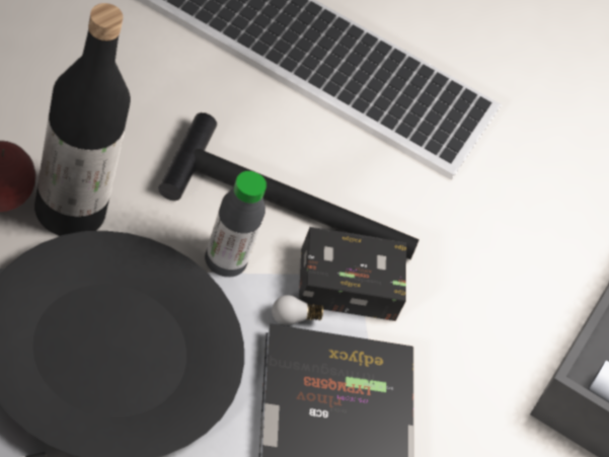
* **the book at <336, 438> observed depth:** 165cm
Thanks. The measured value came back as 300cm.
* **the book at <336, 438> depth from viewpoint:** 300cm
